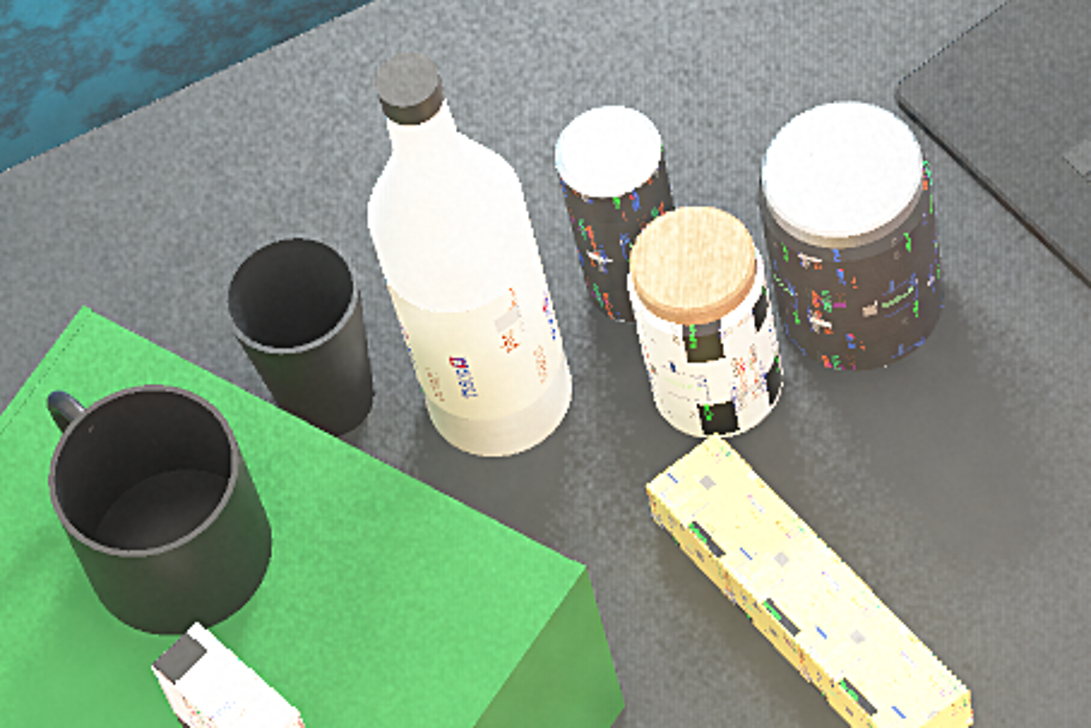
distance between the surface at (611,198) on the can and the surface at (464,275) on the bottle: 0.11 meters
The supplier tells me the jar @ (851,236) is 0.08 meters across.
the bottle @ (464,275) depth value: 2.09 meters
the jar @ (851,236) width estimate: 0.08 meters
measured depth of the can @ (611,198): 2.15 meters
